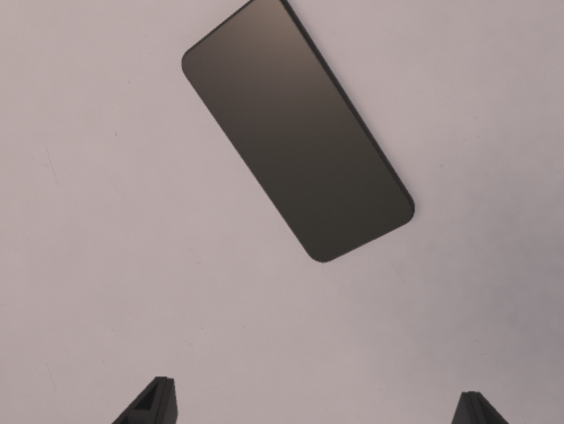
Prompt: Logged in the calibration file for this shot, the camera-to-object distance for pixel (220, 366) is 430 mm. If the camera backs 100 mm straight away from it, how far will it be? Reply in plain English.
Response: It works out to 530 mm.

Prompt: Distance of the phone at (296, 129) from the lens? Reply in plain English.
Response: The phone at (296, 129) has a depth from the camera of 324 mm.

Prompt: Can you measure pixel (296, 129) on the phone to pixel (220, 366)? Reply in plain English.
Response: Pixel (296, 129) on the phone and pixel (220, 366) are 215 mm apart.

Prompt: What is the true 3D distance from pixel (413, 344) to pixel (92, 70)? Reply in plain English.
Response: The direct distance between pixel (413, 344) and pixel (92, 70) works out to 295 mm.

